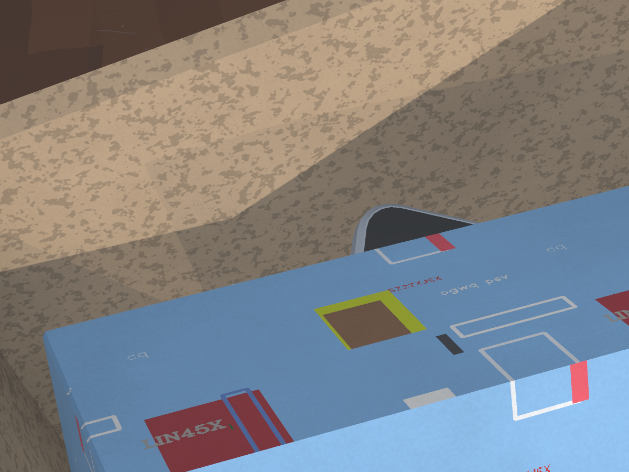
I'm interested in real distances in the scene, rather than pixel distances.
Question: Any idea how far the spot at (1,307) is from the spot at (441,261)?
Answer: 15 cm

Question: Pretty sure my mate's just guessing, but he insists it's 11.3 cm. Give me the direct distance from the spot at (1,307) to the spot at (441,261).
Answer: 15 cm

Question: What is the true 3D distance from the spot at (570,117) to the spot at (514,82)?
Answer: 2.8 cm

